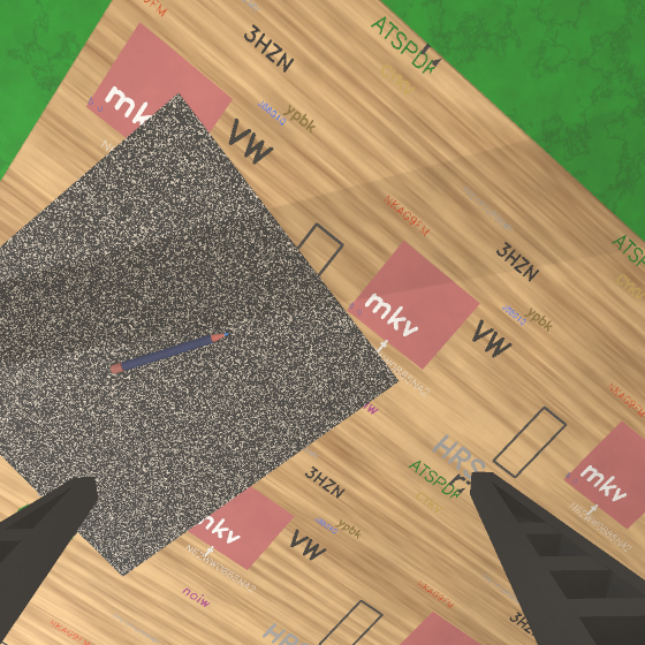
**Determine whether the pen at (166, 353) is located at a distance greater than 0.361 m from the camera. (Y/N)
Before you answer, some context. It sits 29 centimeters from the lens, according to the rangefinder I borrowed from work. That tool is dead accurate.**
N

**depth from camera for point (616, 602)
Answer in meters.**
It's 0.05 m away.

